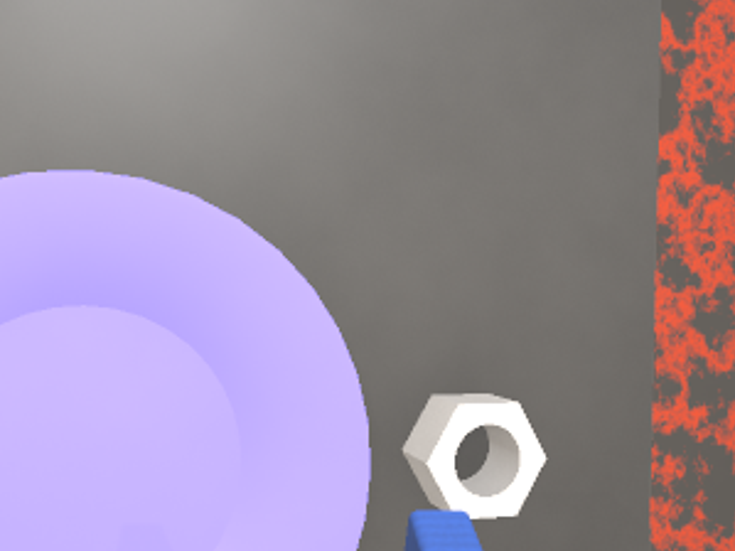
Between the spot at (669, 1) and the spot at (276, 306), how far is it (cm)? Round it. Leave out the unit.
130
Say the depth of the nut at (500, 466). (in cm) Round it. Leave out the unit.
23
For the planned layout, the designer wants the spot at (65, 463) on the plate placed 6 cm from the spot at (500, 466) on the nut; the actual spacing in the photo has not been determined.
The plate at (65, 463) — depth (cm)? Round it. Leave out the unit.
19
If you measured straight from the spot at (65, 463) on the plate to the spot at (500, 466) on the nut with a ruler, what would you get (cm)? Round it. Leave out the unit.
12
